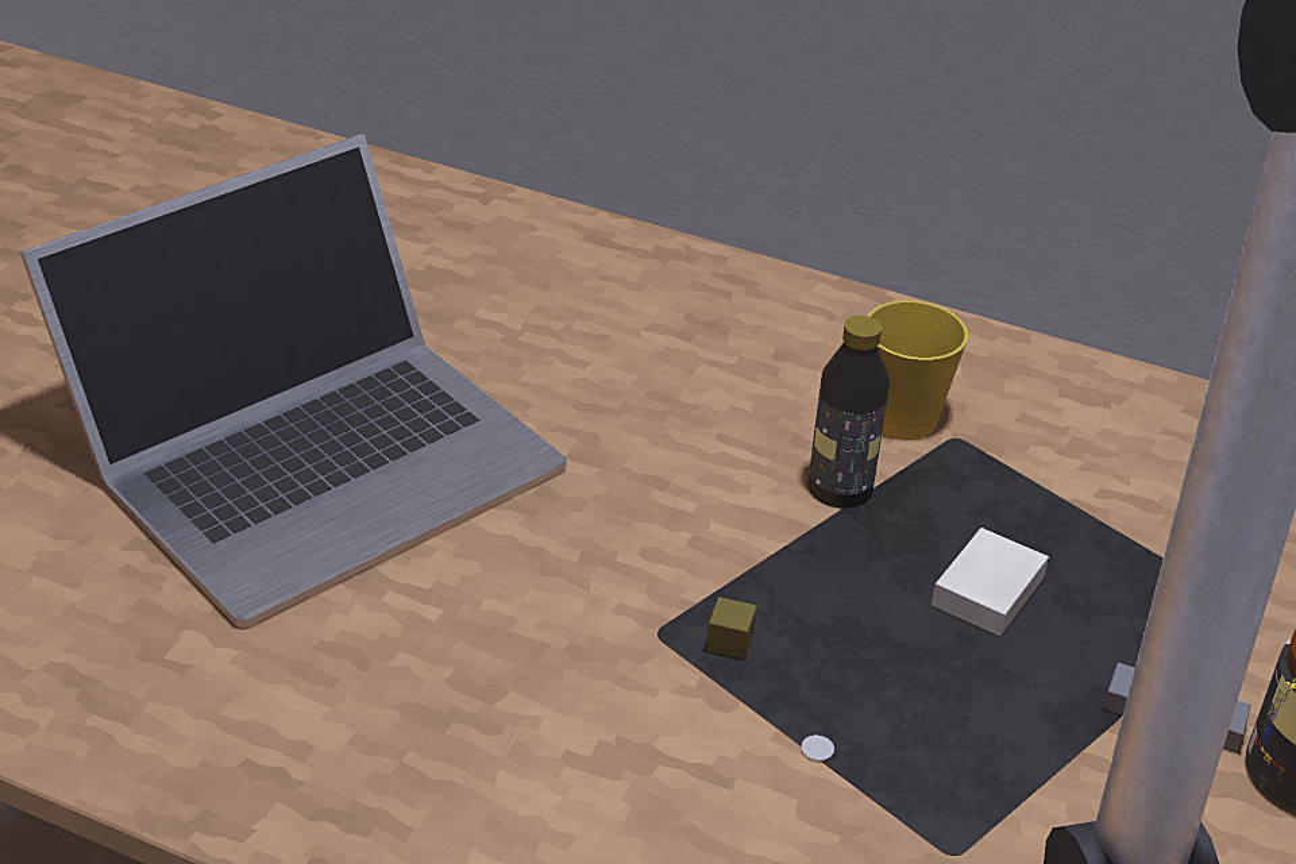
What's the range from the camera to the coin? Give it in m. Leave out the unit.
1.35
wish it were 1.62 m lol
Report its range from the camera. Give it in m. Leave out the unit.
1.35
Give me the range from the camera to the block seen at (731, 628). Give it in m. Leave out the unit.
1.41
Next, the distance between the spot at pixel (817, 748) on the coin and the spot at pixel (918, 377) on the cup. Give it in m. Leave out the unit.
0.38
